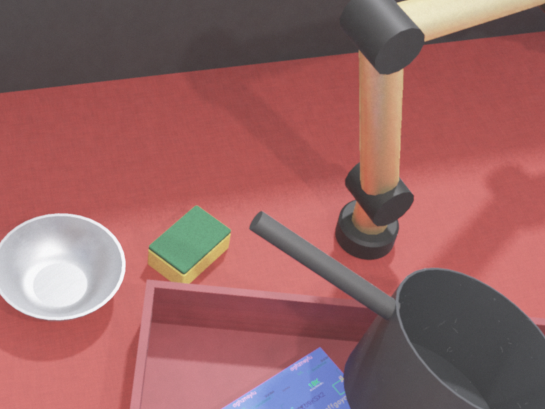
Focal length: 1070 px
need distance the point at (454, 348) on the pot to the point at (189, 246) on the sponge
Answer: 333mm
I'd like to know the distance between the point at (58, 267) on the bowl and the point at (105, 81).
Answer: 323mm
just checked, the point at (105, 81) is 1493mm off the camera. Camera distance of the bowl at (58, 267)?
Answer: 1284mm
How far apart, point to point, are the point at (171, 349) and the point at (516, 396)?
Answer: 388mm
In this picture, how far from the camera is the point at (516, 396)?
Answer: 1166mm
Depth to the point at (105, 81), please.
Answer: 1493mm
